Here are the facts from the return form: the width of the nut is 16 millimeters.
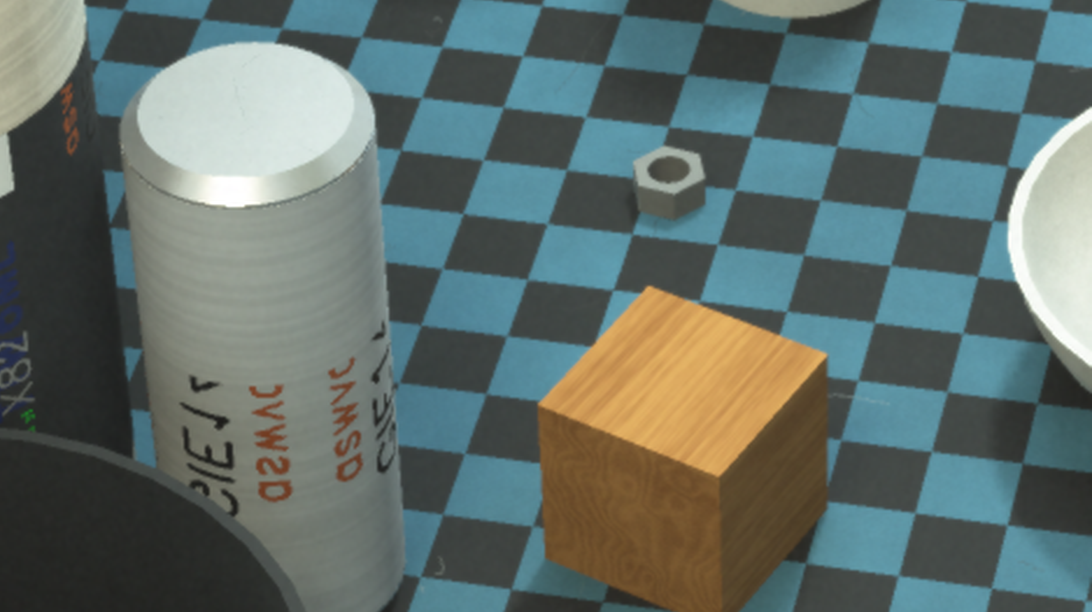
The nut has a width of 16 millimeters.
